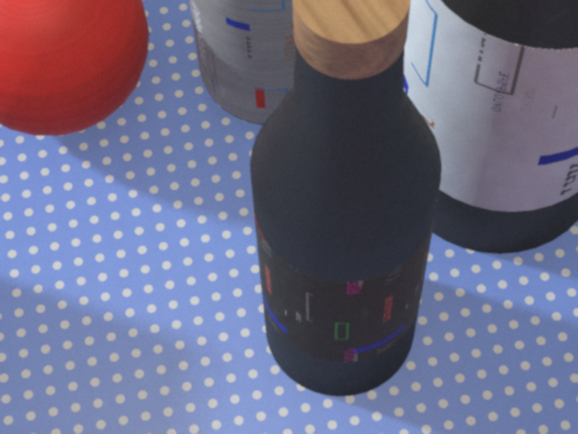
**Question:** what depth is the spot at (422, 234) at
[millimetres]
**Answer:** ~438 mm

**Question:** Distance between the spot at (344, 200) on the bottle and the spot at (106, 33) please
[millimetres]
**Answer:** ~178 mm

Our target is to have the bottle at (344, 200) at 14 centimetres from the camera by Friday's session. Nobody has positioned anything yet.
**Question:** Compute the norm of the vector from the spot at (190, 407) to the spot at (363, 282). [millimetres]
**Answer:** ~131 mm

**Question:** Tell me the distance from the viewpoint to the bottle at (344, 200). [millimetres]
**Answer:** ~405 mm

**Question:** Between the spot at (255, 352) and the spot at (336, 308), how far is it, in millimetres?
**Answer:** ~99 mm

